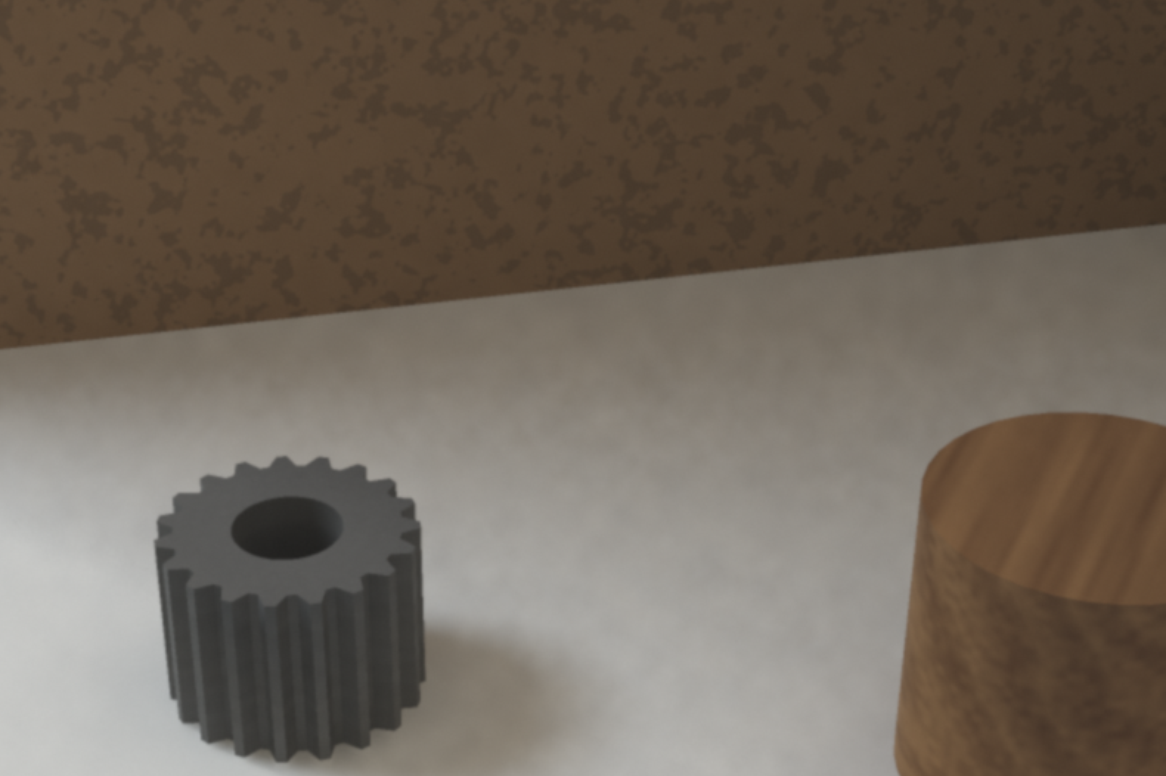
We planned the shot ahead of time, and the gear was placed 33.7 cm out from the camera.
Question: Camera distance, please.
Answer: 33.7 cm

